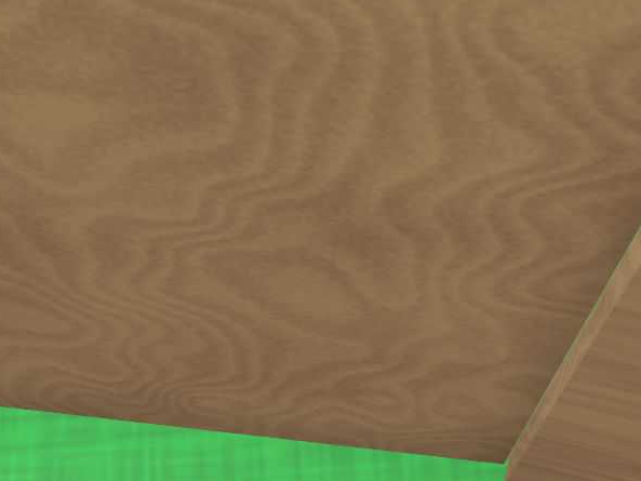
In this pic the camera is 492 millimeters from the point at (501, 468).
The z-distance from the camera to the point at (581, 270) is 329 millimeters.
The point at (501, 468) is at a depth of 492 millimeters.
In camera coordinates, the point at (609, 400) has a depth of 378 millimeters.
